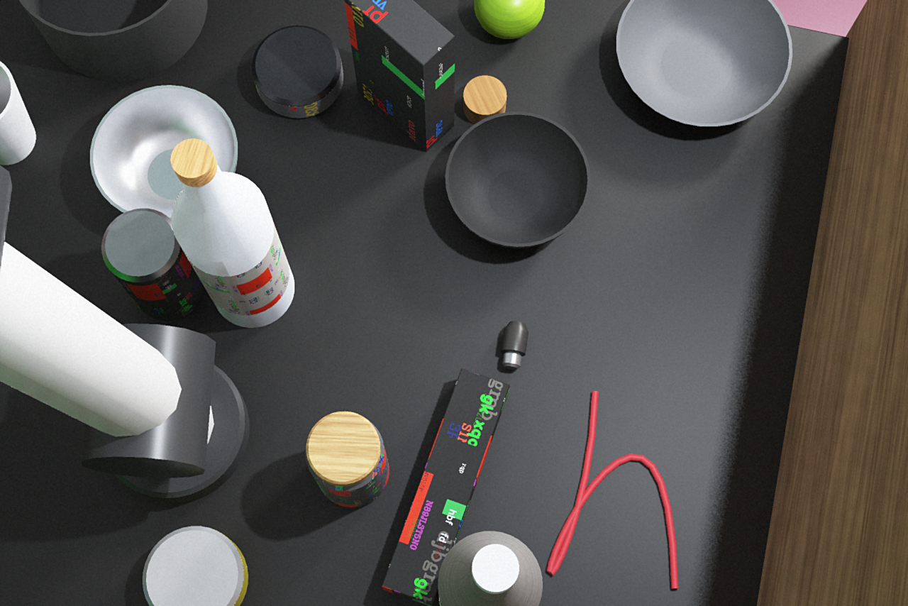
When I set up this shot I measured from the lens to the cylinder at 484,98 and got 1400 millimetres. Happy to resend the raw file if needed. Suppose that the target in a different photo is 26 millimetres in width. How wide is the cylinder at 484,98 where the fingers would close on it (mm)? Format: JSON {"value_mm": 48}
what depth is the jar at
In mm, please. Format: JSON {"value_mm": 1182}
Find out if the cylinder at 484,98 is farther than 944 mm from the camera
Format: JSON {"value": true}
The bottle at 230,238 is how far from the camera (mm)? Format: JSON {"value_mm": 1136}
